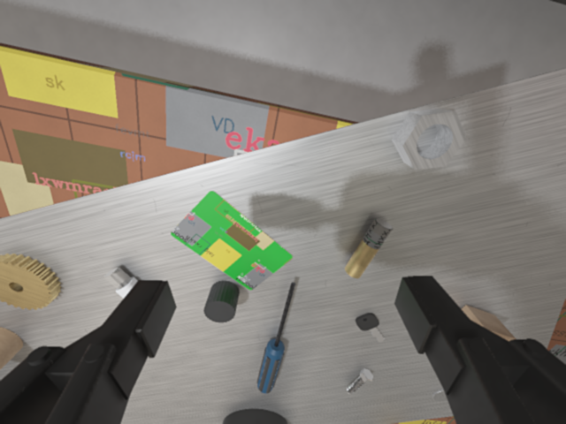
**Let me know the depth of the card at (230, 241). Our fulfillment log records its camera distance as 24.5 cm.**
24.5 cm.

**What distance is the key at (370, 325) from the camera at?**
Depth: 29.9 cm.

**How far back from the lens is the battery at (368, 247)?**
The camera is 23 cm from the battery at (368, 247).

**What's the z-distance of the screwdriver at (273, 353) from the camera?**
That's 29.5 cm.

